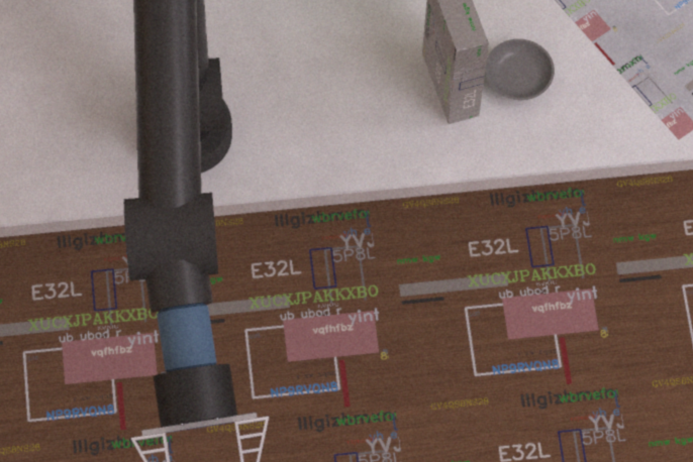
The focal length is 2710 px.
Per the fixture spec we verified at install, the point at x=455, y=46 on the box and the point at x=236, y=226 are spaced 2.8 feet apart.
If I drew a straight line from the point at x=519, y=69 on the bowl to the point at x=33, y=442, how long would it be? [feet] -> About 3 feet
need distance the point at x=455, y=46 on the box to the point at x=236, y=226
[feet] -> 2.8 feet
